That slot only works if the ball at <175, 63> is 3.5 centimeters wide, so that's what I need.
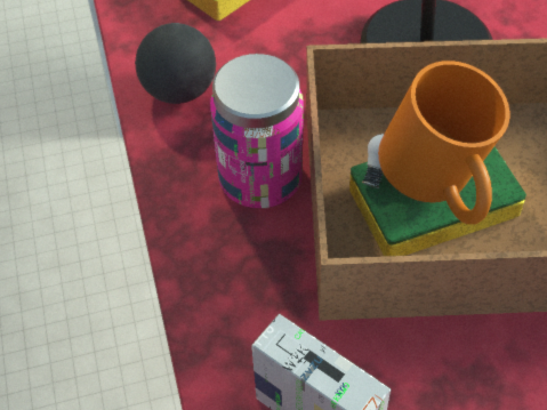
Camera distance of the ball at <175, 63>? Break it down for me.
Actual size ~ 6.4 cm
Endpoints: (135, 63), (215, 63)
Size in pixels = 215 - 135 = 80 px
Focal length ~ 940 px
Distance from the camera = focal length * actual size / size in pixels = 940 * 6.4 / 80 = 75.2 cm
